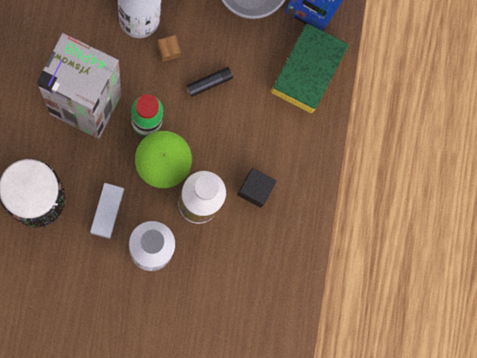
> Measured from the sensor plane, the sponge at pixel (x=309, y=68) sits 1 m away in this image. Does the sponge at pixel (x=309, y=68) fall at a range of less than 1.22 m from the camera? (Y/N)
Y.
